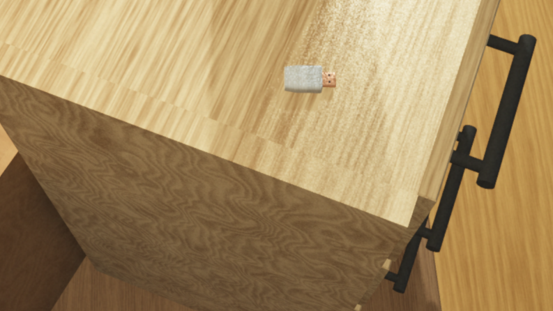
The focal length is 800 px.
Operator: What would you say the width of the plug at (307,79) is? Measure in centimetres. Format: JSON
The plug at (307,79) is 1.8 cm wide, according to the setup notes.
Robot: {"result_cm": 1.8}
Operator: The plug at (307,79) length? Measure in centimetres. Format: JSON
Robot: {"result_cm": 3.3}
